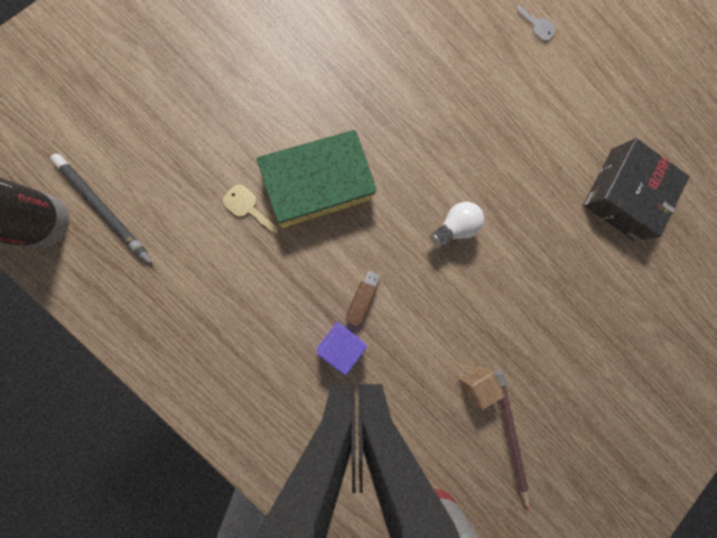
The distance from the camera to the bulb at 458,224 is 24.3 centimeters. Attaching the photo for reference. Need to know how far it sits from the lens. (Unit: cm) I'll go with the given 24.3 centimeters.
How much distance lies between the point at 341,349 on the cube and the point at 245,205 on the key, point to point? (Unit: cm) It comes to 12.6 centimeters.
